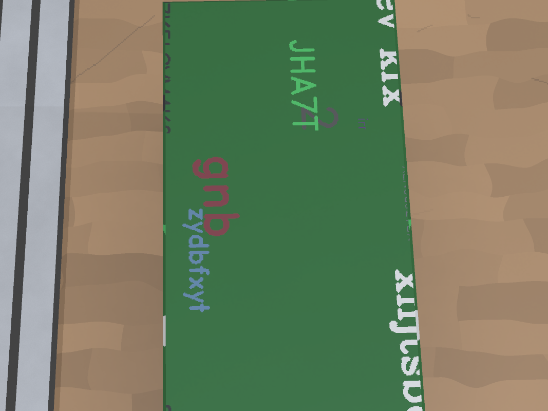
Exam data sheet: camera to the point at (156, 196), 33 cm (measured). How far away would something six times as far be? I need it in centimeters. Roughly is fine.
198 cm
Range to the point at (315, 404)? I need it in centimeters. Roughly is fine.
25 cm
